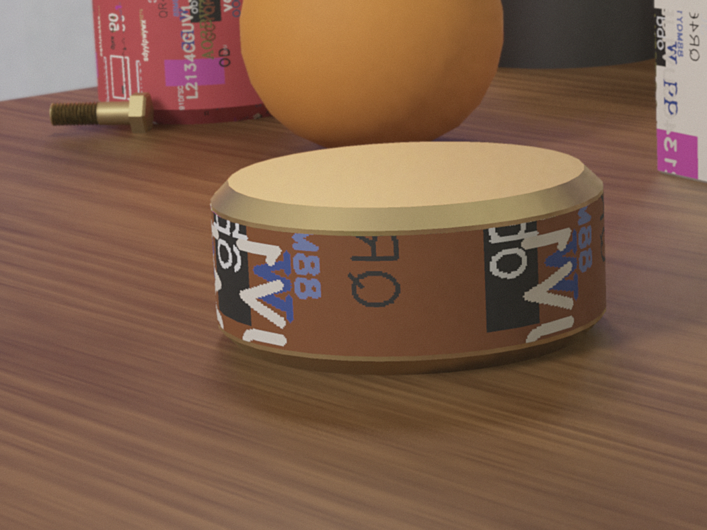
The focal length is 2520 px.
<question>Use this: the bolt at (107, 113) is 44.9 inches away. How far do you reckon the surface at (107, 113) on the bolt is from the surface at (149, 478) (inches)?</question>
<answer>roughly 21.1 inches</answer>
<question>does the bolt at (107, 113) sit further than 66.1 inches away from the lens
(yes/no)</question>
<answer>no</answer>
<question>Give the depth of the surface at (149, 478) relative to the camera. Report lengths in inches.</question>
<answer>roughly 24.5 inches</answer>
